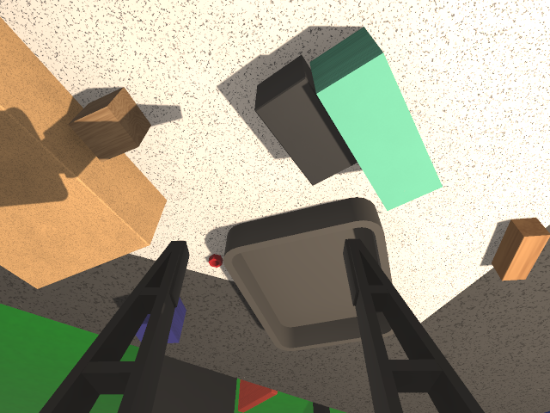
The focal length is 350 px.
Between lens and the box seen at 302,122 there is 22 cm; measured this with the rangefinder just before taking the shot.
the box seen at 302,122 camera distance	22 cm
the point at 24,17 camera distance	22 cm
